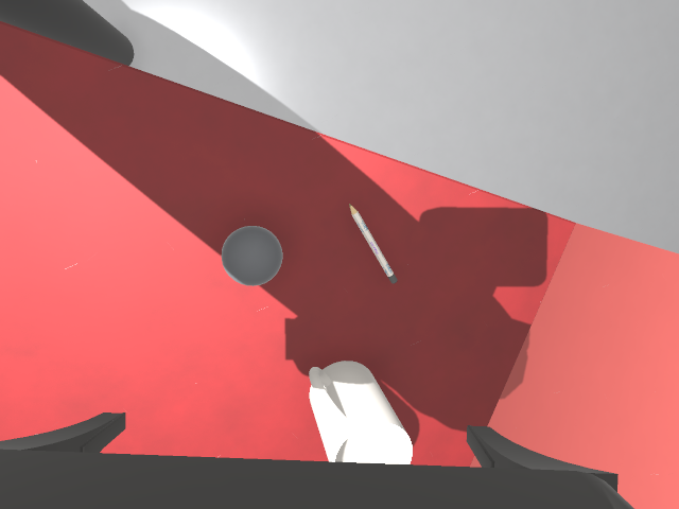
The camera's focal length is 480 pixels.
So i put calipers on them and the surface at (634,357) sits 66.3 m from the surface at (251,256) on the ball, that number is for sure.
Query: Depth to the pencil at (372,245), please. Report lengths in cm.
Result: approximately 49.7 cm
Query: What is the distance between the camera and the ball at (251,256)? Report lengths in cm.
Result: approximately 42 cm
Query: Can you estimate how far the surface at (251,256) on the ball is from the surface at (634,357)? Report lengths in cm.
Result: It looks closer to 66.3 cm, so I'd double-check that 66.3 m.
